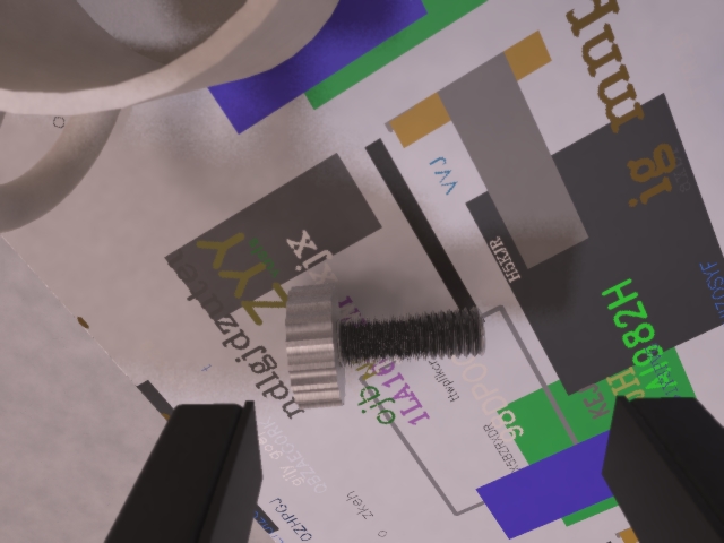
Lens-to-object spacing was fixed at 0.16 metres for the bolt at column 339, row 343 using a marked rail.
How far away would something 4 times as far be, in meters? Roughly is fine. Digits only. 0.64
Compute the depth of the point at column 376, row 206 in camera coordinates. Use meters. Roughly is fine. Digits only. 0.17
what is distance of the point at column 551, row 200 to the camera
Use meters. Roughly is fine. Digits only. 0.17
